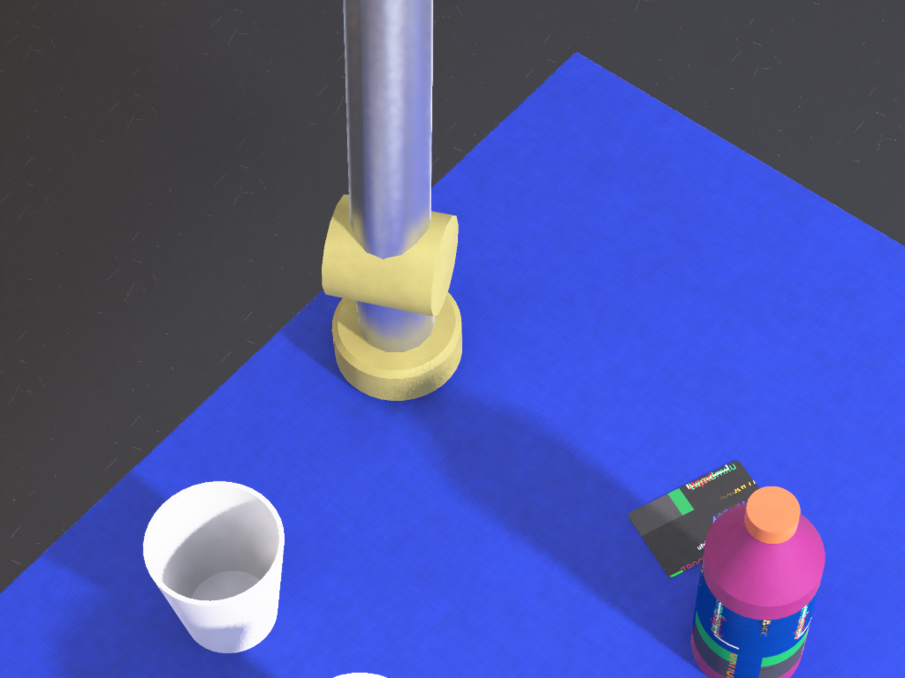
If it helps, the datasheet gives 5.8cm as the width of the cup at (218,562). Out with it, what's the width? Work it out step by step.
True size = 5.8 cm, as given
So the width is 5.8 cm.
